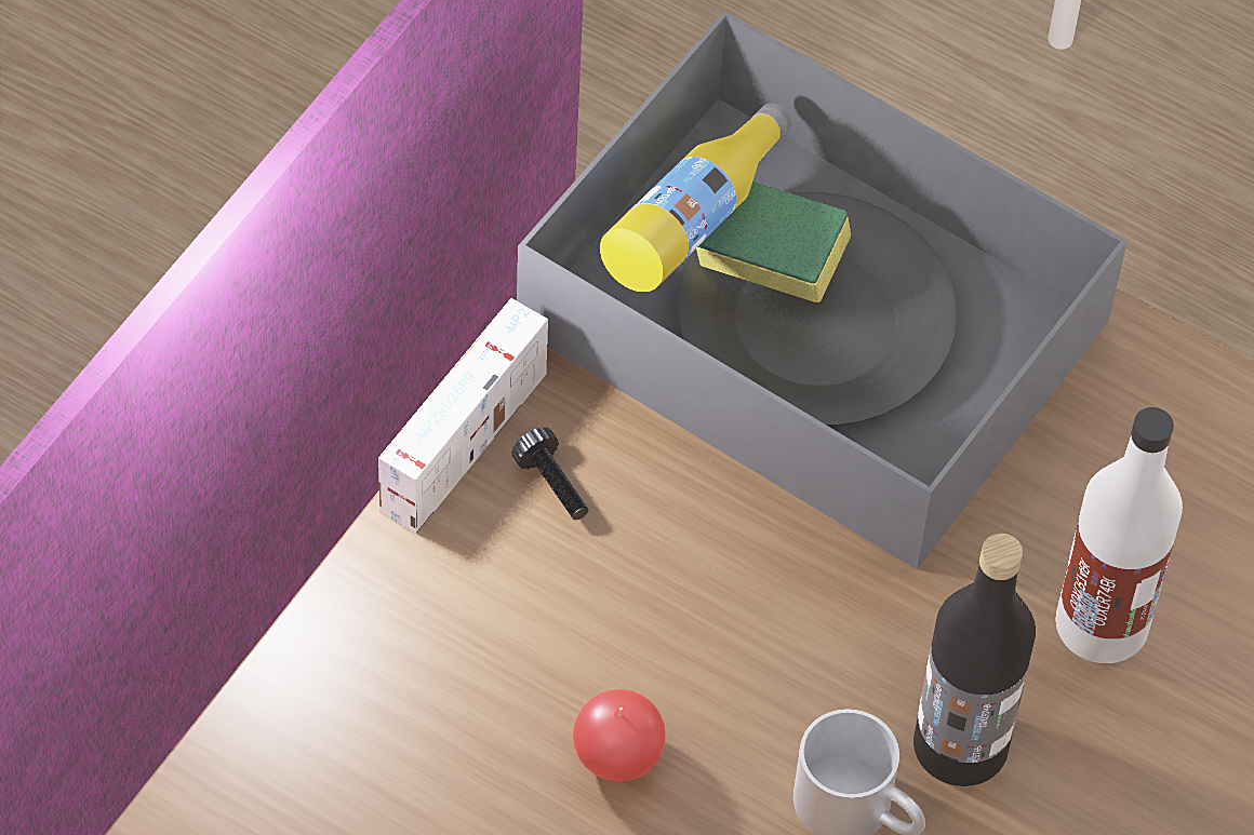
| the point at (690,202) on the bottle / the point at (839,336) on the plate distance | 19cm |
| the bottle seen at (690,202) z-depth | 353cm |
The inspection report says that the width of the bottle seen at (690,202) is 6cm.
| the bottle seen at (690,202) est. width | 6cm |
